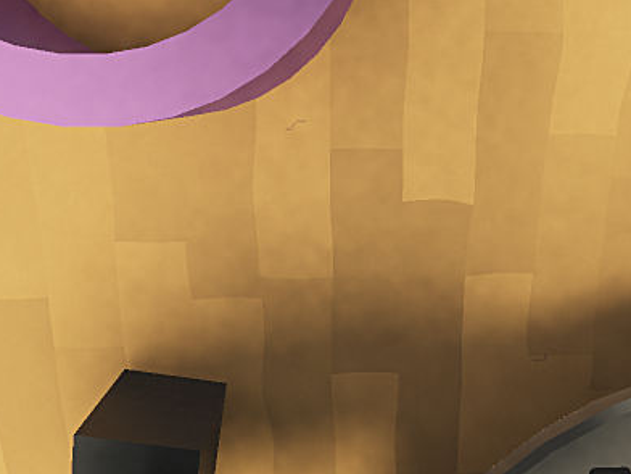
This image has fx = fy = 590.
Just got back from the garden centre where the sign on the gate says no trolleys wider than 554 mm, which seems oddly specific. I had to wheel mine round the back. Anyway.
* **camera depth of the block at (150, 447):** 131 mm.
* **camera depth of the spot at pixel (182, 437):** 134 mm.
